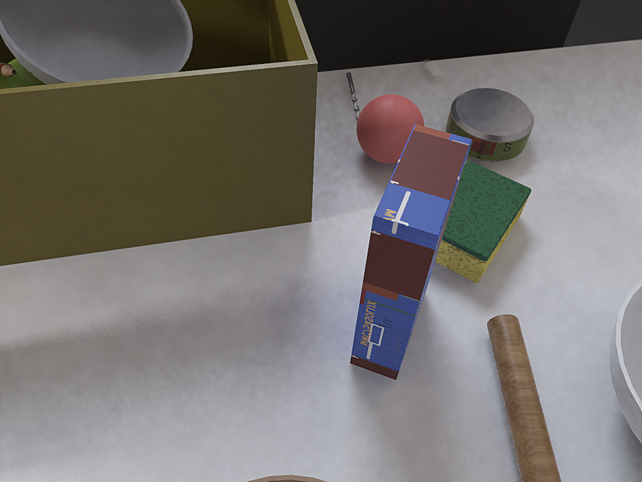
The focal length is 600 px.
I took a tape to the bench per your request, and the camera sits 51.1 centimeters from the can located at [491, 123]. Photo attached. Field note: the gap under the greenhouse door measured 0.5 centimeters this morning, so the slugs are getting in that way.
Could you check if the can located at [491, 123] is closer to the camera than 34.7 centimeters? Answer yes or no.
no
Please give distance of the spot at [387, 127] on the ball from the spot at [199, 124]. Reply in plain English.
I get 16.5 centimeters.
